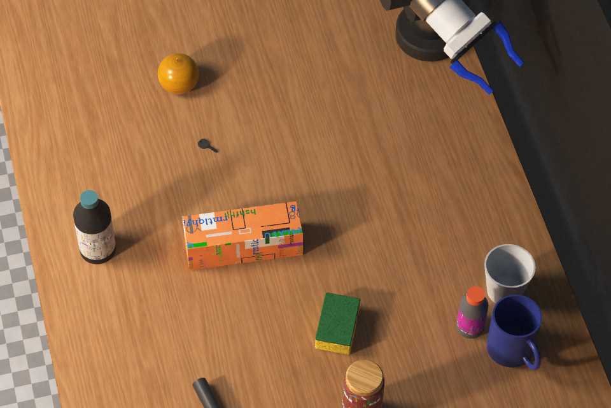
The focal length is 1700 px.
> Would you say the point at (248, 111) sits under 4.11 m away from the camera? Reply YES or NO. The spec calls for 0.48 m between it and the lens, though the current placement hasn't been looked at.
YES
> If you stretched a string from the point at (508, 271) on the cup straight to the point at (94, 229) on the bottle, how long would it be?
It comes to 0.72 m.
